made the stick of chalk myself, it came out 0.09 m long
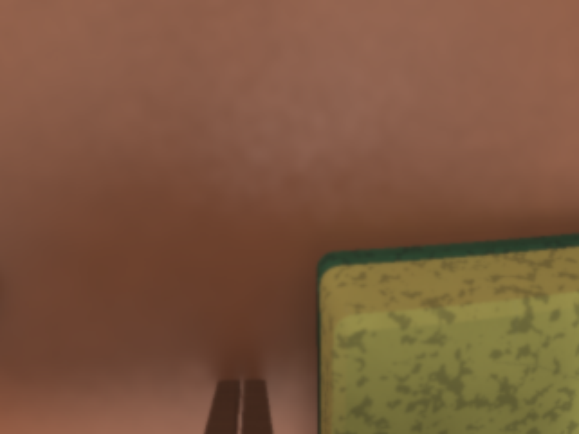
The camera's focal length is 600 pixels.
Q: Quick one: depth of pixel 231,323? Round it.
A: Approximately 0.13 m.
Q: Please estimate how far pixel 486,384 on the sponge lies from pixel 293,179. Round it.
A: Around 0.05 m, point to point.
